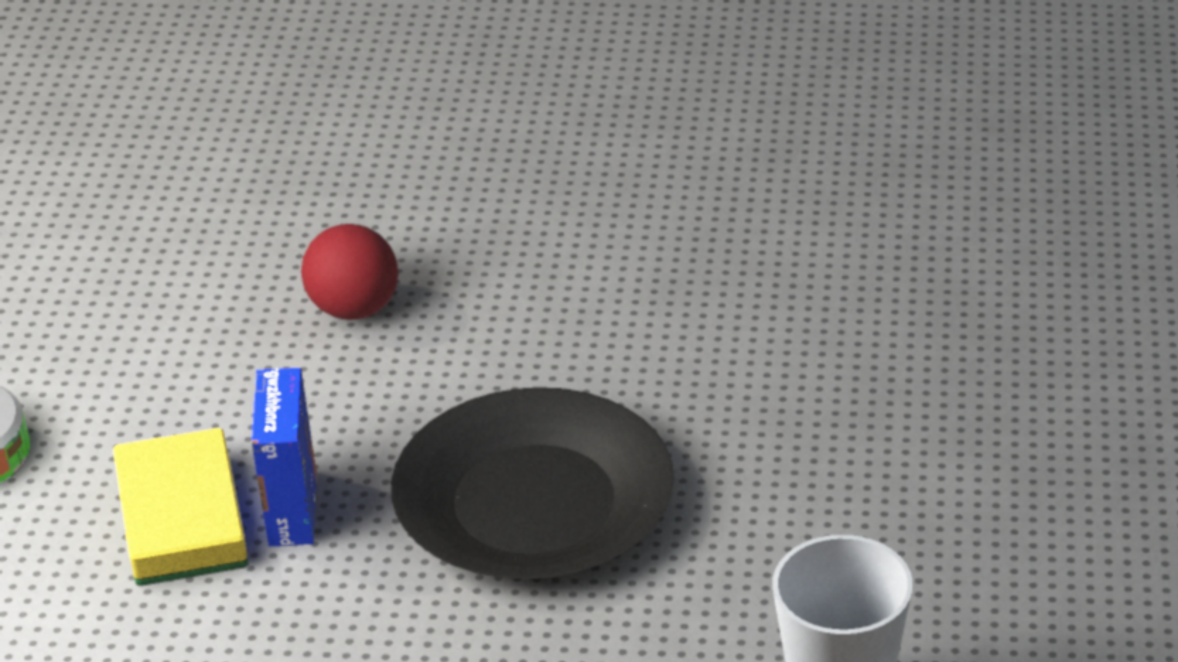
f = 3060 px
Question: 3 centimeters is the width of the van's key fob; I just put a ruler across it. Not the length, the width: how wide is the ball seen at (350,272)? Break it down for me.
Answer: Distance ≈ 210.3 cm
Edge pixels: (301, 271), (398, 271)
Apparent size = 398 - 301 = 97 px
Real size = distance × apparent size / focal length = 210.3 × 97 / 3060 = 6.7 cm
